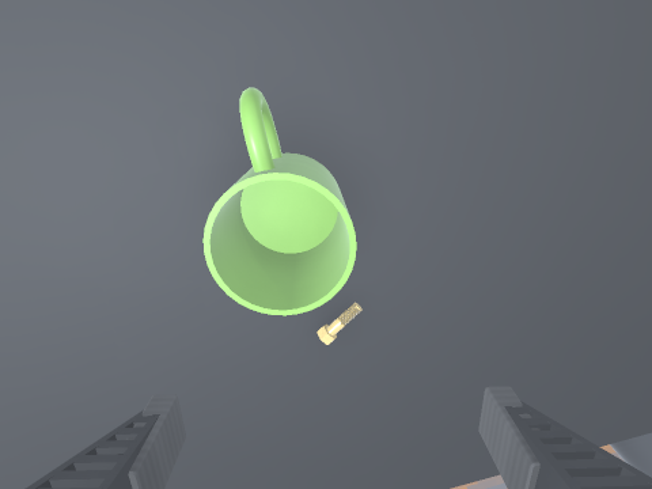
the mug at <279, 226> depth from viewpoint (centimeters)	23.8
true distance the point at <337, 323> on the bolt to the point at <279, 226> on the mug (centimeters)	8.4
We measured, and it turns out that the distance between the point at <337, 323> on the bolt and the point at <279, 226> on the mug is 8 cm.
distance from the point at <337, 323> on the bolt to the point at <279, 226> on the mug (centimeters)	8
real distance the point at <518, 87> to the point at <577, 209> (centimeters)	9.1
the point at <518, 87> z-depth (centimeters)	20.8
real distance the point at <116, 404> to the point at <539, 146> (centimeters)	35.3
